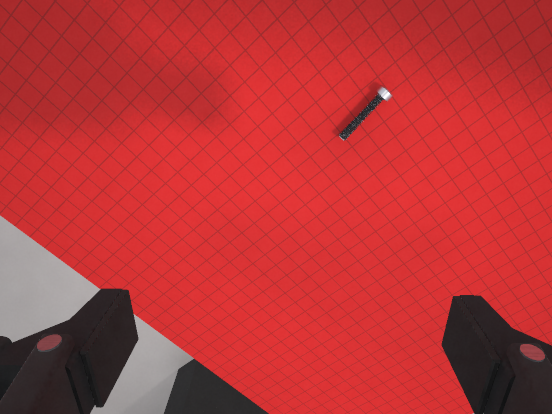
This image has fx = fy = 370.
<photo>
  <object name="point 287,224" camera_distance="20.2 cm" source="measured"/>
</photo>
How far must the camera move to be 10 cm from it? 10.2 cm
